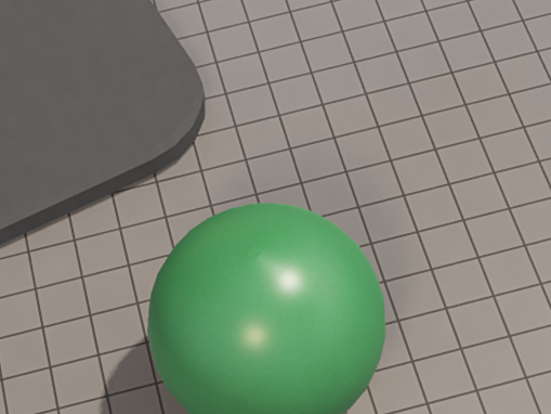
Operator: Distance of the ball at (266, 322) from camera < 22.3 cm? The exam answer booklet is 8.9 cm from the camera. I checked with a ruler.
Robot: no
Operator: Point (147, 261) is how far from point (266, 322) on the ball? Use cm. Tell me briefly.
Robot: Somewhere around 8.5 cm.
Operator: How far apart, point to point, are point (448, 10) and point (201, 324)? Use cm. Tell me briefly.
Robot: Around 16.1 cm.
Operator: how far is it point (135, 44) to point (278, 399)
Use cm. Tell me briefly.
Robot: Roughly 14.6 cm in a straight line.
